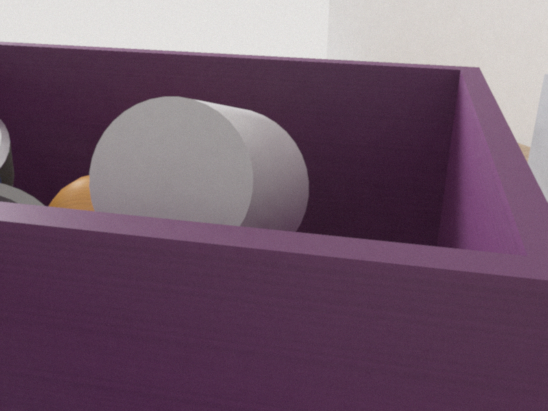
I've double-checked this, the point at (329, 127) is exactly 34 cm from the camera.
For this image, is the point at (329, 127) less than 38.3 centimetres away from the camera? Yes.
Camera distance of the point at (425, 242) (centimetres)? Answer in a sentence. The point at (425, 242) is at a depth of 35.5 centimetres.
